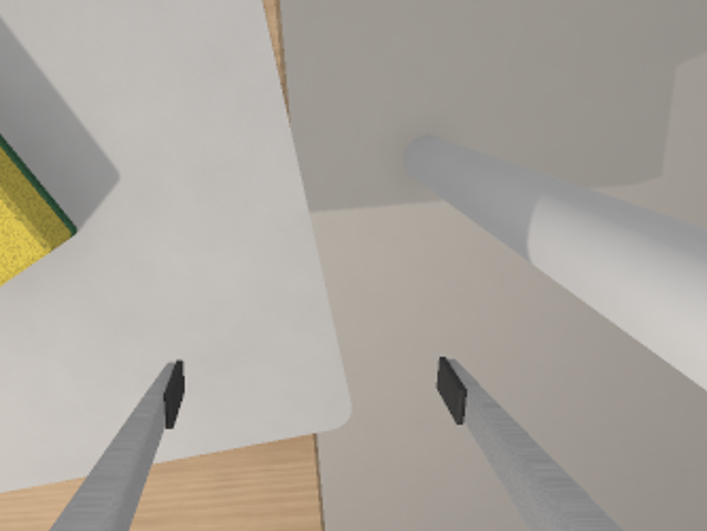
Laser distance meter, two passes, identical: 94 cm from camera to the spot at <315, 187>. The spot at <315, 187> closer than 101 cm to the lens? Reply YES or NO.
YES.
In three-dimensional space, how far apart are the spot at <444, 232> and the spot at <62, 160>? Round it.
88 cm.
